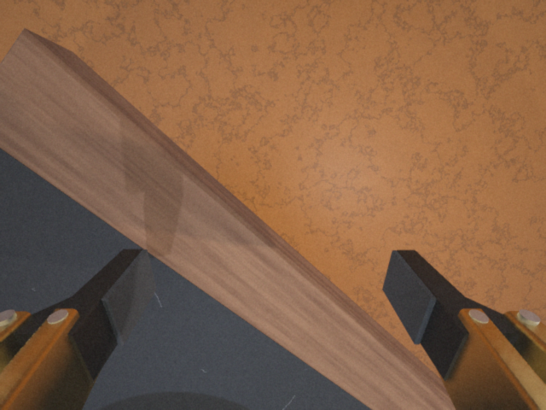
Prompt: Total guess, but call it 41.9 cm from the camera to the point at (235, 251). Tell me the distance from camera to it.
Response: 12.3 cm

